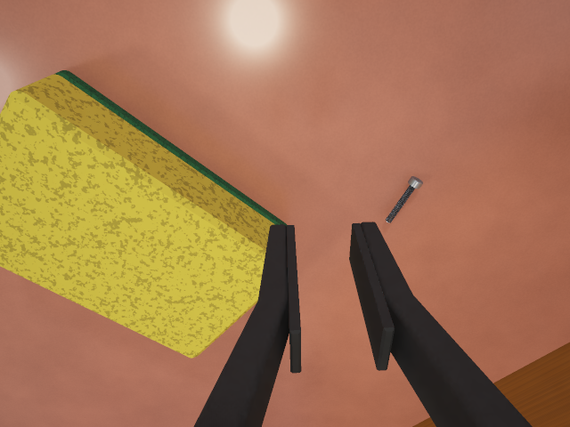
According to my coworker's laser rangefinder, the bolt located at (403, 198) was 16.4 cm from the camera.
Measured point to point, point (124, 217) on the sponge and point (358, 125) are 9.4 cm apart.
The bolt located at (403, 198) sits 16.4 cm from the camera.
